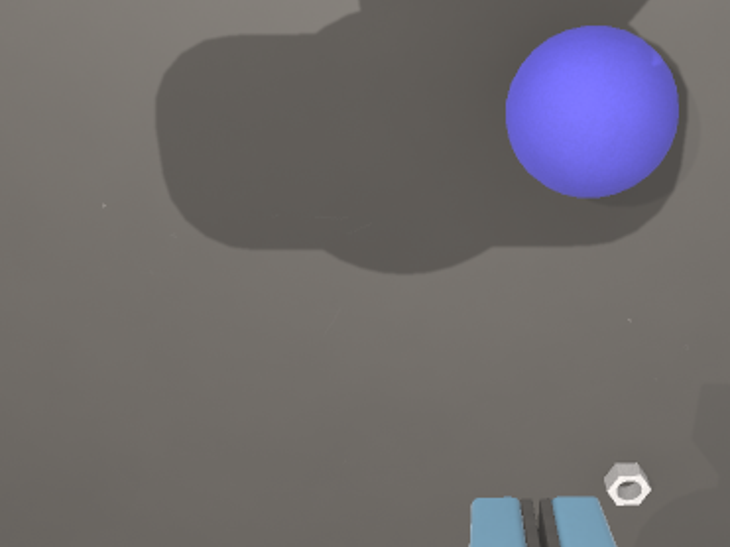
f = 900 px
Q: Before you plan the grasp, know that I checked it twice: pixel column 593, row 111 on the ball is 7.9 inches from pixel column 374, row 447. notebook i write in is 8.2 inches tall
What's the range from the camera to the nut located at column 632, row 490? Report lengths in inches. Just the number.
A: 16.3
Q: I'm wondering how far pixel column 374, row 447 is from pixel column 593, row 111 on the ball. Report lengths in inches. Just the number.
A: 7.9
